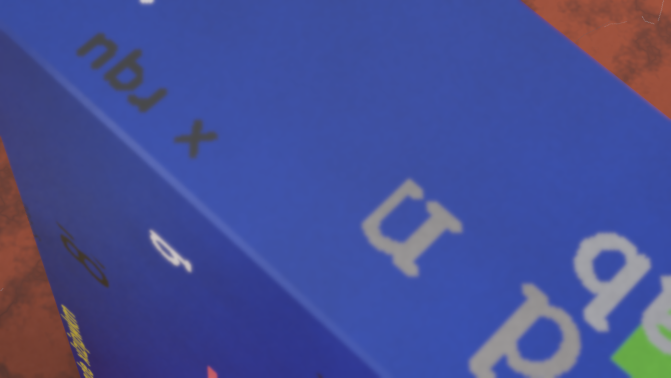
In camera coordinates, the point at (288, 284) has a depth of 0.174 meters.
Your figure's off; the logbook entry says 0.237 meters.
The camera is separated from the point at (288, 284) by 0.237 meters.
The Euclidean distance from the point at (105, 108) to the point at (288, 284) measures 0.048 meters.
